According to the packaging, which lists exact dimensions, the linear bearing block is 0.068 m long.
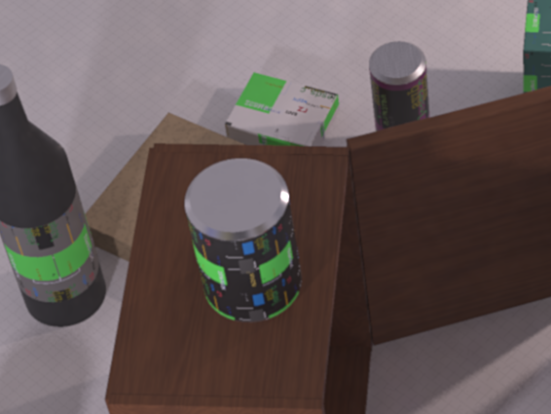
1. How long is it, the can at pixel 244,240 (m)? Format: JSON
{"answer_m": 0.13}
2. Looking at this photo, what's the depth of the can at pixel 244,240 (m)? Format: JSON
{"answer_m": 1.42}
